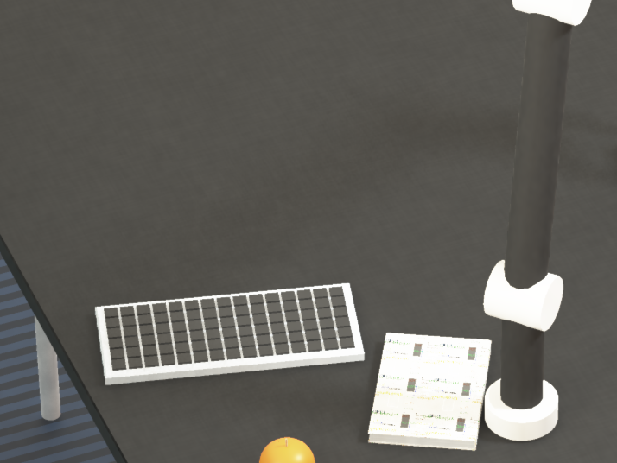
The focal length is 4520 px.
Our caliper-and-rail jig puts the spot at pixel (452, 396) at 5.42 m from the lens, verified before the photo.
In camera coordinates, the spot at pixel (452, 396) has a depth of 5.42 m.
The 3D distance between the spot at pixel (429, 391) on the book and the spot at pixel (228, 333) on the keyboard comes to 0.27 m.
